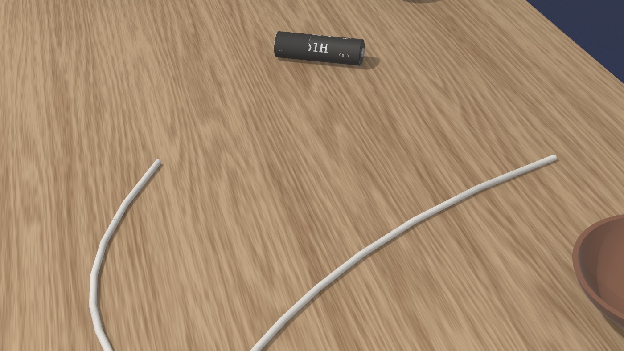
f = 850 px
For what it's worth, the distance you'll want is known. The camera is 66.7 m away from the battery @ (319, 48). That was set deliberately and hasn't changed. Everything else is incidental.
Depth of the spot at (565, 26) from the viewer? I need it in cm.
Depth: 274.2 centimetres.

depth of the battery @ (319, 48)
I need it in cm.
About 66.7 centimetres, going by the photo. Is 66.7 m a typo?

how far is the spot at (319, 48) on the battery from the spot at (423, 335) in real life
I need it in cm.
Looks like 29.7 centimetres.

